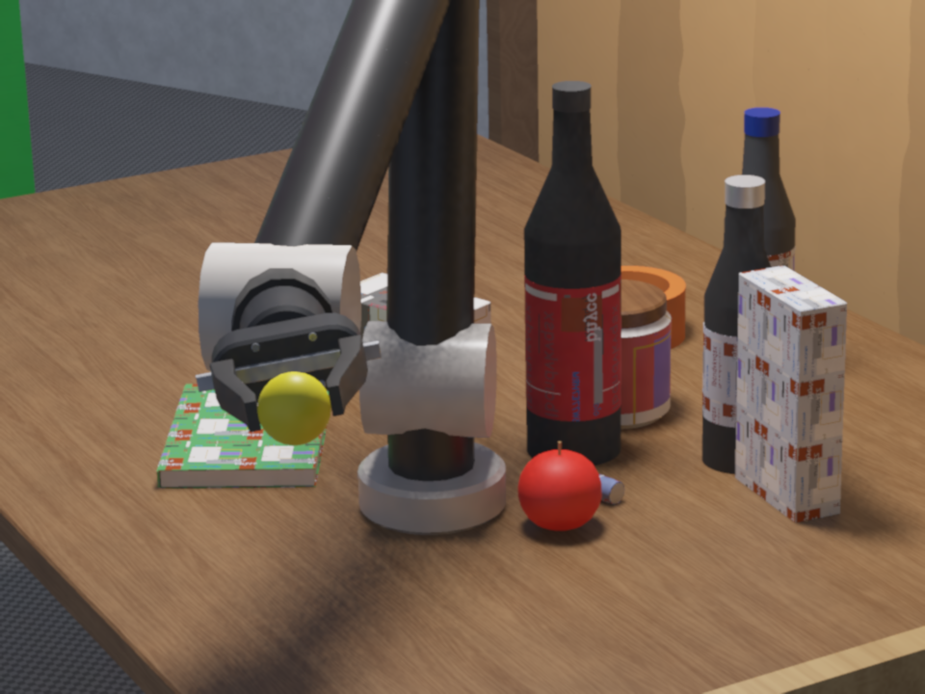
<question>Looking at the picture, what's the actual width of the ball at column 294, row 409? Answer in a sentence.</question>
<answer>It measures about 0.04 metres.</answer>
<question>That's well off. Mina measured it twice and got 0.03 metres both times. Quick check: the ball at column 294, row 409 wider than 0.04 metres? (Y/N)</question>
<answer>N.</answer>
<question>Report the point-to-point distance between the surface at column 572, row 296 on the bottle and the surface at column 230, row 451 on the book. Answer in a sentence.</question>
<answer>I get 0.23 metres.</answer>
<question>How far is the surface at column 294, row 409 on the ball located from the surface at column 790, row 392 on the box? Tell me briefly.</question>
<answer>0.48 metres</answer>
